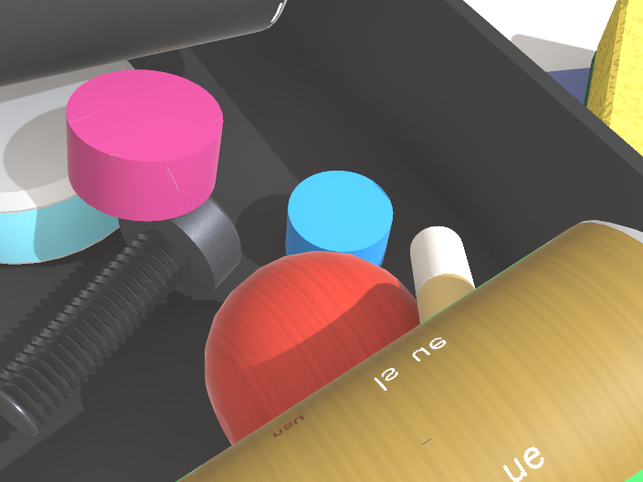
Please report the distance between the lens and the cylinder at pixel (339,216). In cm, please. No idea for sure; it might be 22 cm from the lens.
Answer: 27.3
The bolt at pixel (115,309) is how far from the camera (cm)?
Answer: 24
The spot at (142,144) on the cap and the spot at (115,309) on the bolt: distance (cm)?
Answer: 4.8
